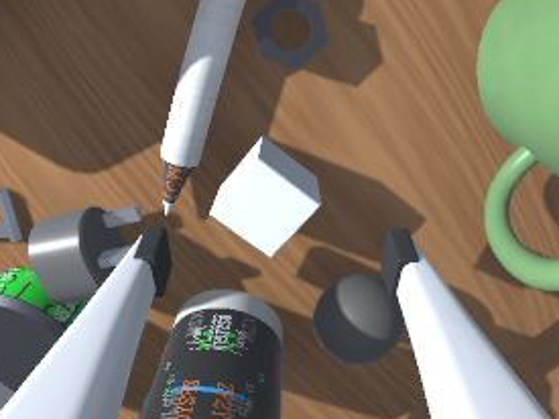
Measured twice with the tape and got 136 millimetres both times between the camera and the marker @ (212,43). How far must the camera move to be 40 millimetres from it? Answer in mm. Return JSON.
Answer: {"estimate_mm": 96}
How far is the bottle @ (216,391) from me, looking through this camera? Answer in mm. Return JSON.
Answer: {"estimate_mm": 141}
